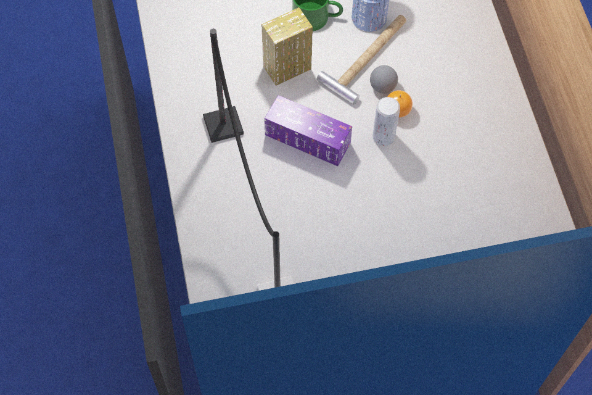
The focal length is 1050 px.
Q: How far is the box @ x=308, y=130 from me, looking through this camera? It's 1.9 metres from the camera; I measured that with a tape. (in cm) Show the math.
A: Depth = 190.0 cm (as stated)
There's nothing to calculate: the depth is 190.0 cm.
